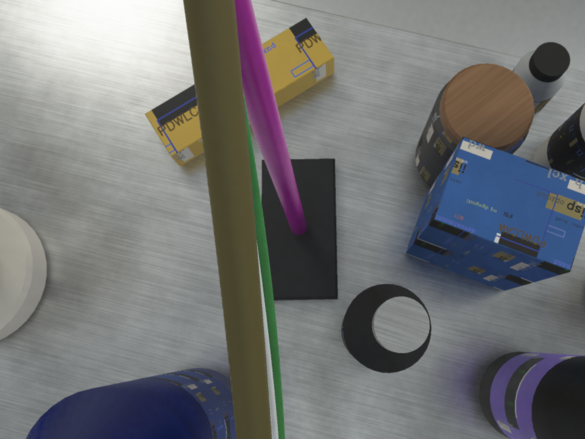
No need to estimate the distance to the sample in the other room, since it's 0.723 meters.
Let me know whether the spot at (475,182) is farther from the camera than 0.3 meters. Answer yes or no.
yes
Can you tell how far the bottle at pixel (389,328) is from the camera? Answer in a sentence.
Relative to the camera, the bottle at pixel (389,328) sits at a depth of 0.335 meters.
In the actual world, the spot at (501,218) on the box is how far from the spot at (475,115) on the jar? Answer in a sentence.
As the crow flies, the spot at (501,218) on the box to the spot at (475,115) on the jar is 0.086 meters.
